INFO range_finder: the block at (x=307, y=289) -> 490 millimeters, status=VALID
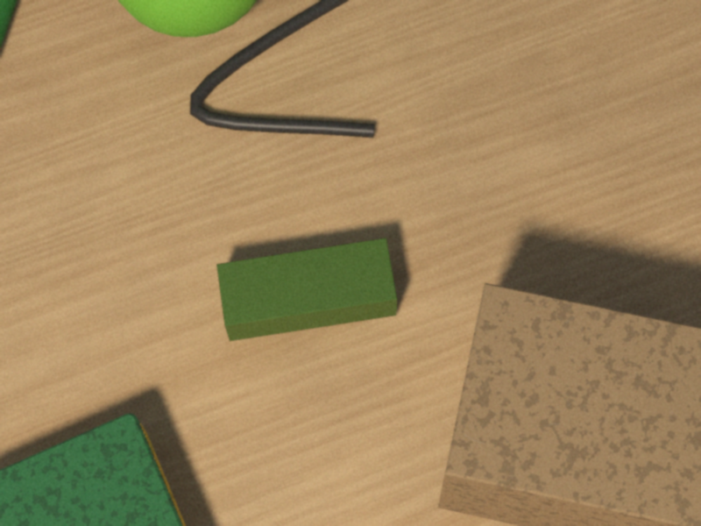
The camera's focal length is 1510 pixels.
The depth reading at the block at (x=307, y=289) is 490 millimeters.
